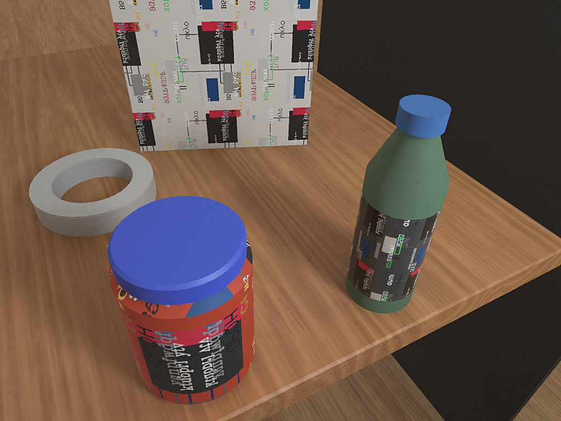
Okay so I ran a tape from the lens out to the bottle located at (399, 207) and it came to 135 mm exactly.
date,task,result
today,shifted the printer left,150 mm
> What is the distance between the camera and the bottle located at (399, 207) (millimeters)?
135
